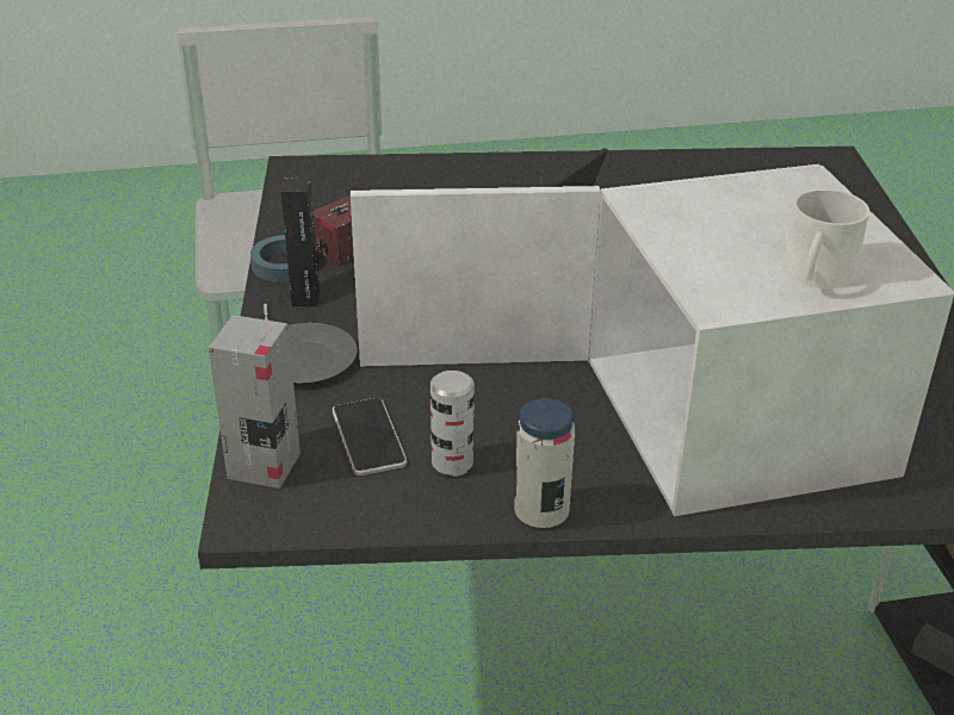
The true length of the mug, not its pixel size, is 0.12 meters.
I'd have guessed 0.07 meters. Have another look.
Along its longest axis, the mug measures 0.12 meters.
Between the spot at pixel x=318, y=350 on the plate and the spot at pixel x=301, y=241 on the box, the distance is 0.17 meters.
